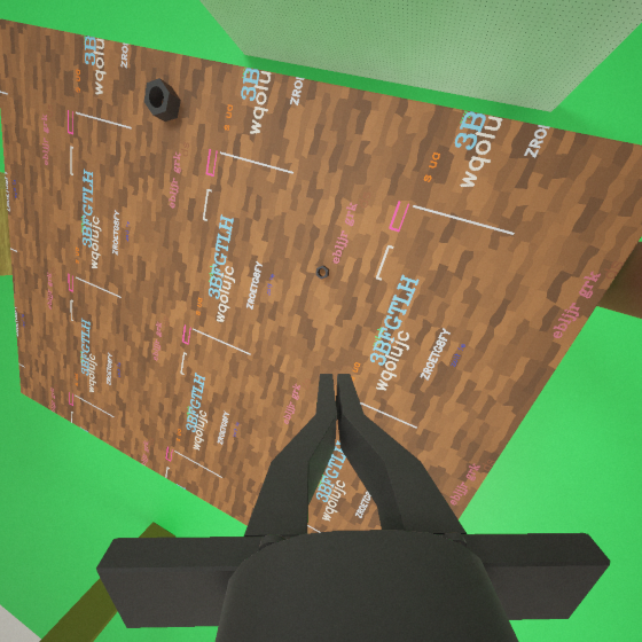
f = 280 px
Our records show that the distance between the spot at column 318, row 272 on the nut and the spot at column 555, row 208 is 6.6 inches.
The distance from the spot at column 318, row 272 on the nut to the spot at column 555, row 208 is 6.6 inches.
